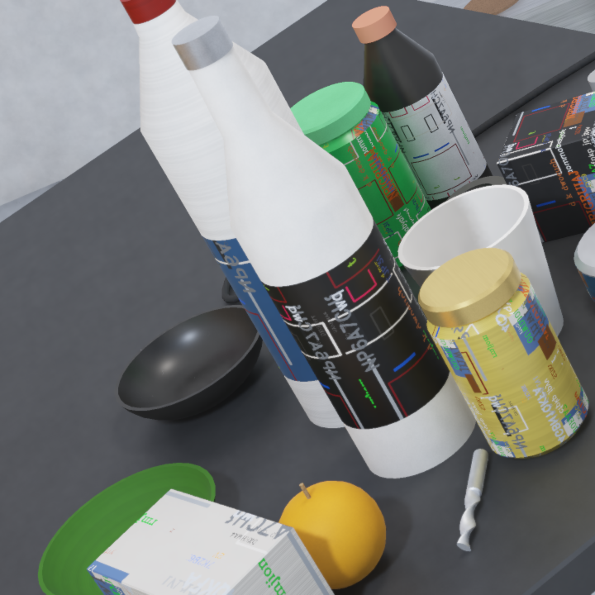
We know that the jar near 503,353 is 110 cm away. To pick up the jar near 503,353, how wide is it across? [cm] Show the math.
Depth ~ 110.0 cm (as stated)
Endpoints: (454, 378), (553, 329)
Size in pixels = sqrt((553 - 454)**2 + (378 - 329)**2) = 110 px
Focal length ~ 1850 px
Real size = depth * size in pixels / focal length = 110.0 * 110 / 1850 = 6.5 cm
